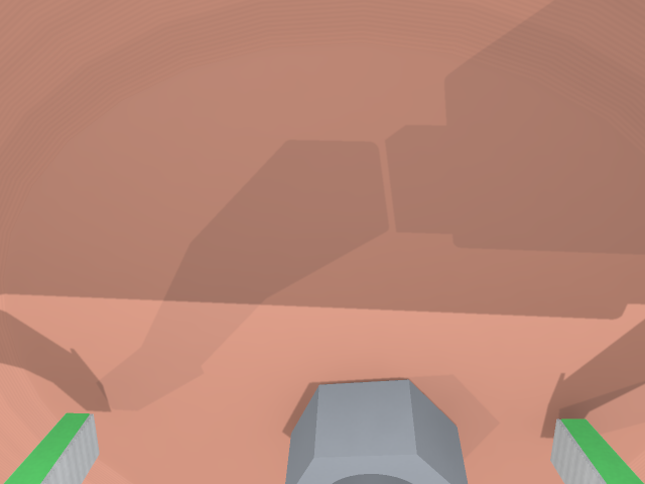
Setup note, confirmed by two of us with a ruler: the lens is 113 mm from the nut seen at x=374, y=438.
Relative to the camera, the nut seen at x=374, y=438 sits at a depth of 113 mm.
